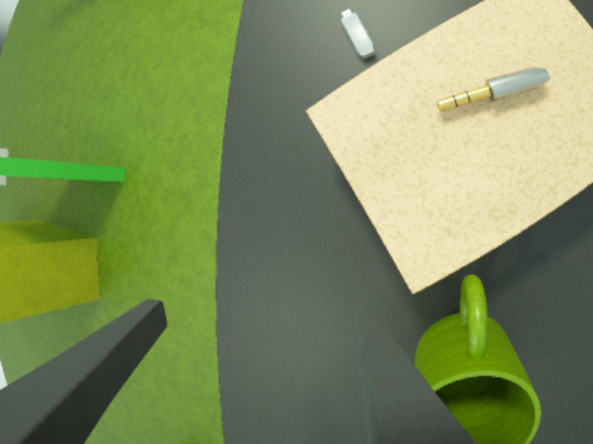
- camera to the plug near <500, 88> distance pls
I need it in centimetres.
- 13.2 cm
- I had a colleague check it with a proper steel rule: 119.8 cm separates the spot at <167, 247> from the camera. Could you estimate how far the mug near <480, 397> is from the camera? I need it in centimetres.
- 18 cm
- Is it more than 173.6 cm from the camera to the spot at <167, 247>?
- no
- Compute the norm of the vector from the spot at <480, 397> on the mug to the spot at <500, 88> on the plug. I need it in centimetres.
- 19.7 cm
